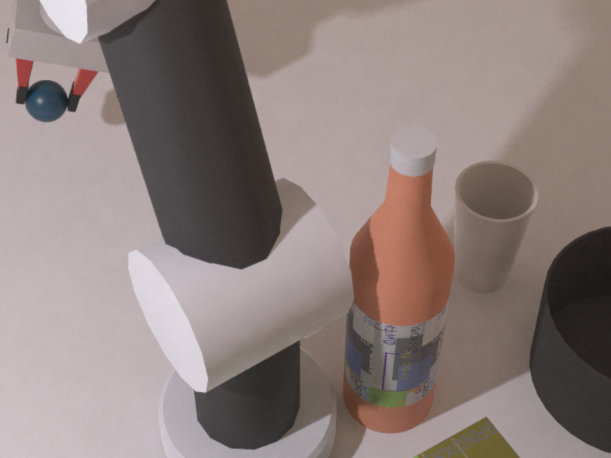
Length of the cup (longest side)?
about 120mm
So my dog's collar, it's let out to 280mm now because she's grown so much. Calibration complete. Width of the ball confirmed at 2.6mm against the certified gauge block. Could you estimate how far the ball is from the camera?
about 1053mm
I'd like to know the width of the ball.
2.6mm can't be right. It looks like about 38mm.
